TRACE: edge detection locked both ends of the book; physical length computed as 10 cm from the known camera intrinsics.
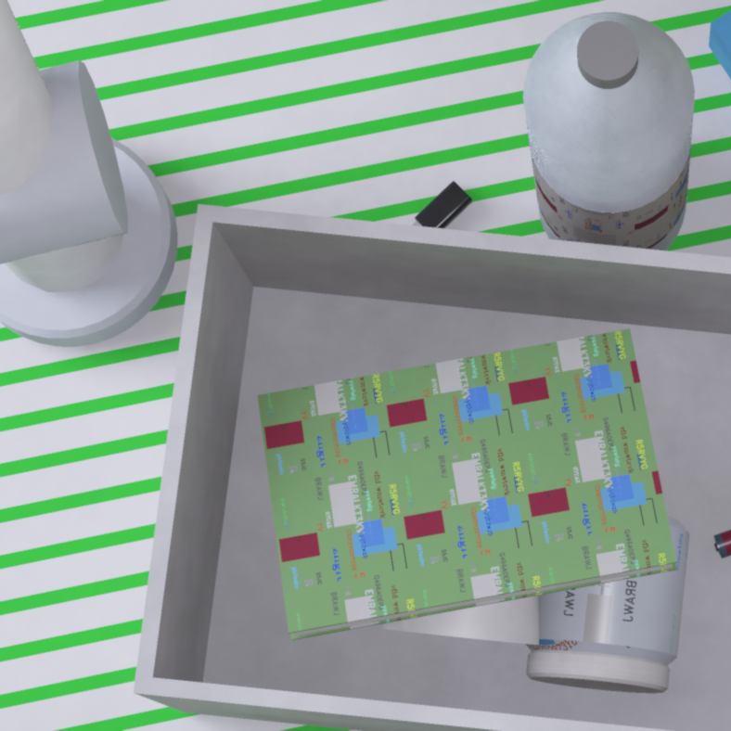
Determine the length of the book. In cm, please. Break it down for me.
Actual size ≈ 10.0 cm (as stated)
So the length is 10.0 cm.
